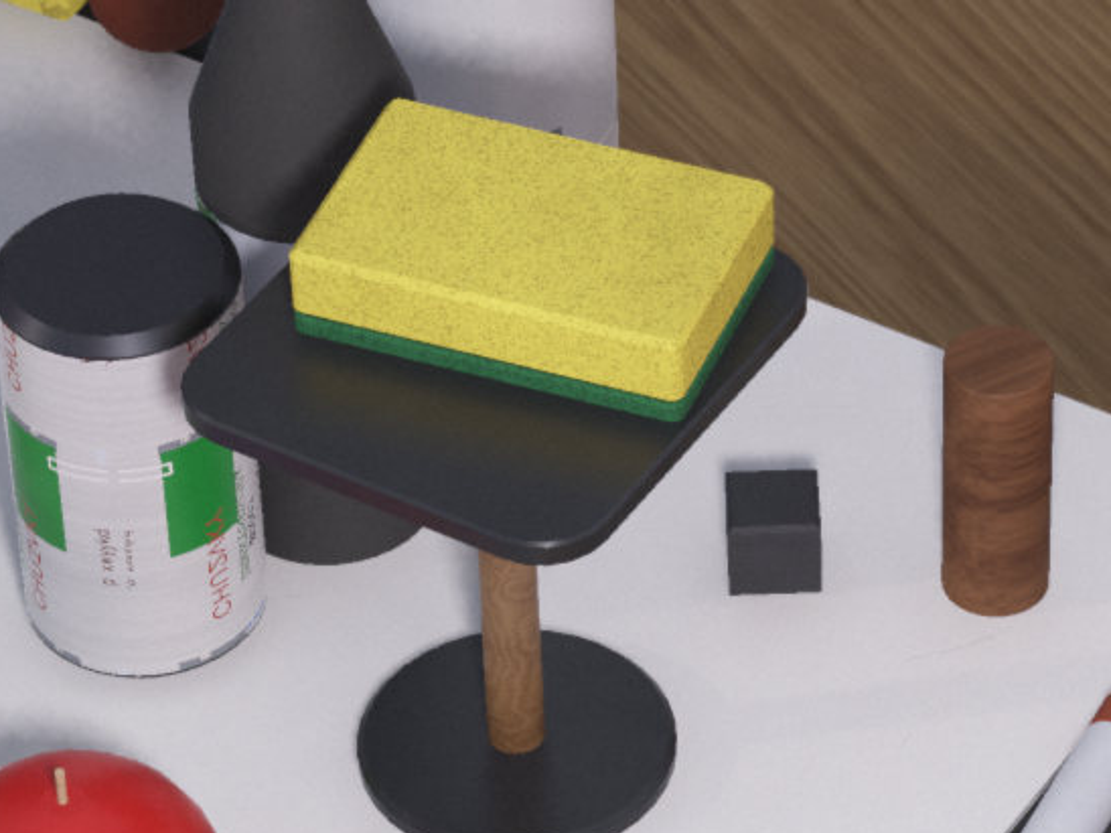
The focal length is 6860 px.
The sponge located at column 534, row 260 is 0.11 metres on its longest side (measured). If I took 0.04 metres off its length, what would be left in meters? It works out to 0.07 metres.
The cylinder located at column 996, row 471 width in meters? The span of the cylinder located at column 996, row 471 from edge to edge is 0.03 metres.
